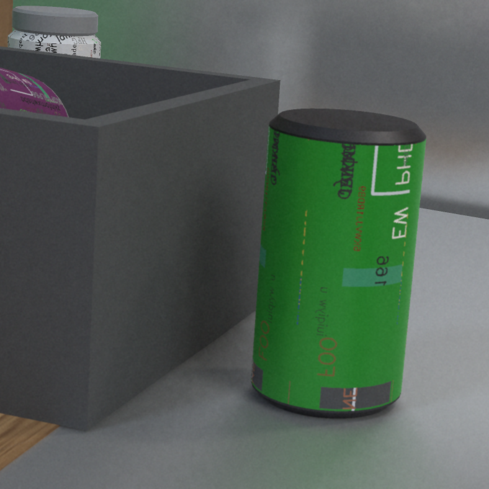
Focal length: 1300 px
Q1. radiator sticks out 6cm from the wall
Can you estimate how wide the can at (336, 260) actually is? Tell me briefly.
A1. Probably around 6.5cm.

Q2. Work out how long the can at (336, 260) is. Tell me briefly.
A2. It comes to about 13cm.

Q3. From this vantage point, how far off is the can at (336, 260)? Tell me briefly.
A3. 52.4cm from the camera.

